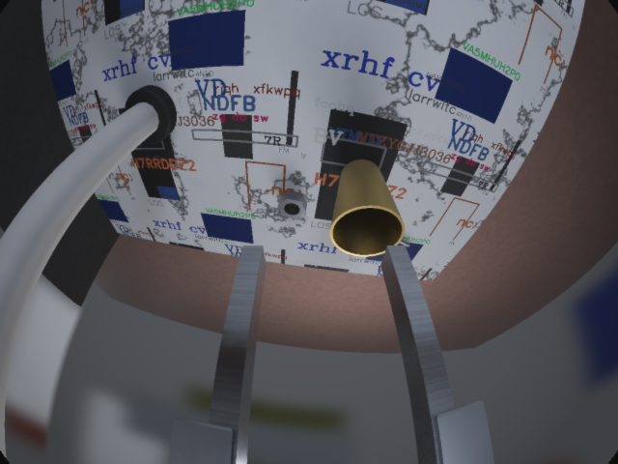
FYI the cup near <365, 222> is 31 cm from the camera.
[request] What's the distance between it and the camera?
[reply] 31 cm
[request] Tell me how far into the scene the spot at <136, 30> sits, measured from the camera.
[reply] 16.3 cm
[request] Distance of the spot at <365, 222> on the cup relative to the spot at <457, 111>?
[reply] 19.6 cm
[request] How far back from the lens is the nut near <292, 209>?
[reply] 37.7 cm
